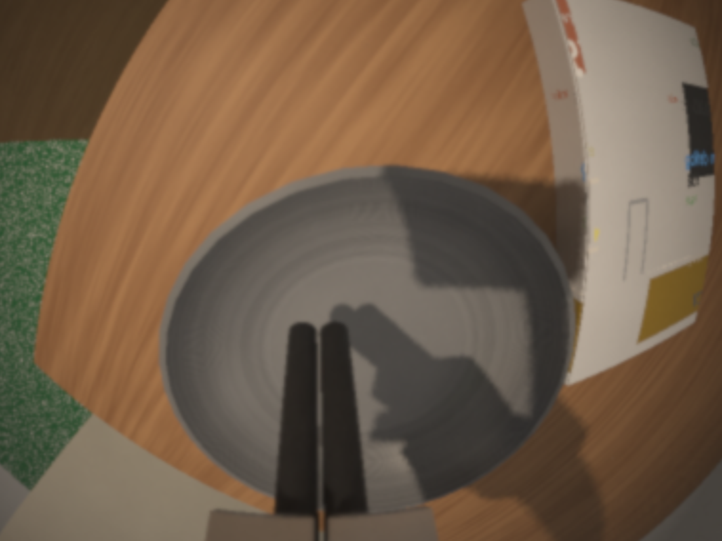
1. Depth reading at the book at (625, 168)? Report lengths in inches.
4.1
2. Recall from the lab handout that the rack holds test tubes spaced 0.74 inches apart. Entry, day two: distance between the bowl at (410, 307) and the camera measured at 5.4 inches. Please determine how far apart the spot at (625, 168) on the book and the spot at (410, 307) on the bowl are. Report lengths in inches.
4.4
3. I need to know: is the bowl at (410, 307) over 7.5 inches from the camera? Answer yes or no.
no
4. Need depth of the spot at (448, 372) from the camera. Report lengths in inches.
5.9
